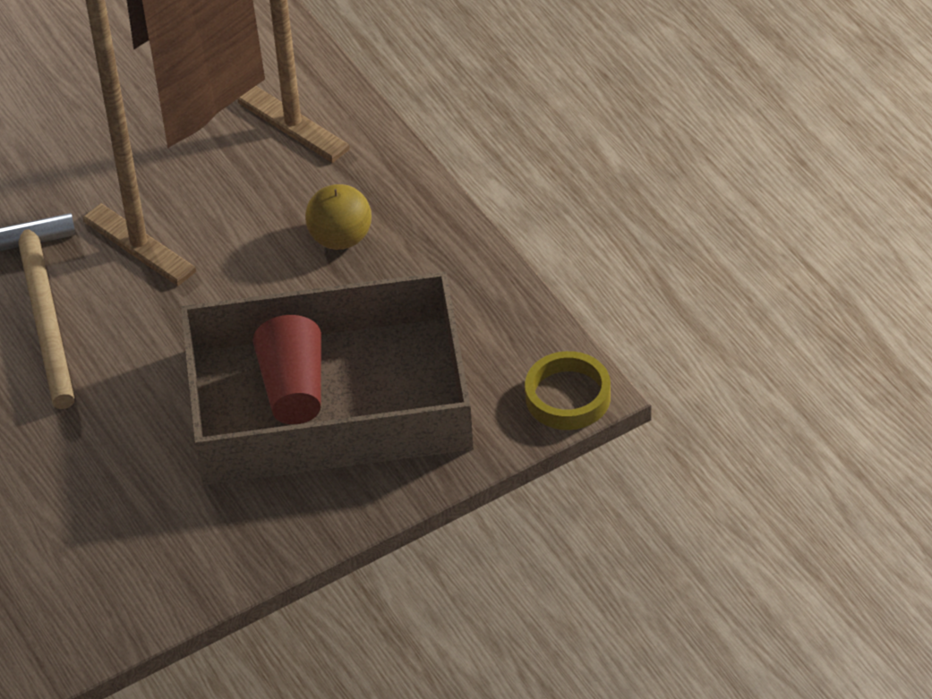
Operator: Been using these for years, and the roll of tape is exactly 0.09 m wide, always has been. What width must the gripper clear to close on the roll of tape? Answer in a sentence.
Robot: You said it's 0.09 m.
